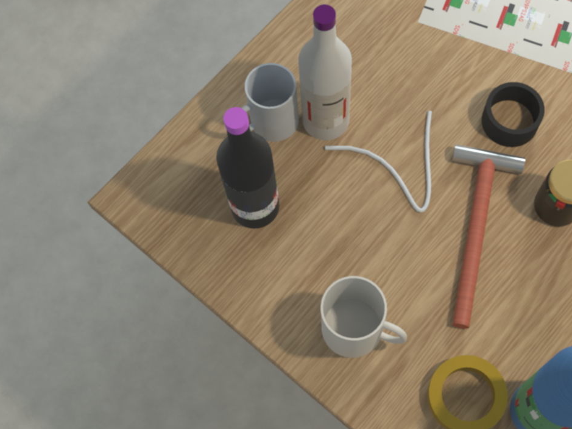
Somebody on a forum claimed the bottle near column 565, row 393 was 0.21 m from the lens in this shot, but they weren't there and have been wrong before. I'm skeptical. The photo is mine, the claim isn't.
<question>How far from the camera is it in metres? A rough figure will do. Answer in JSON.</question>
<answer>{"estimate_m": 1.03}</answer>
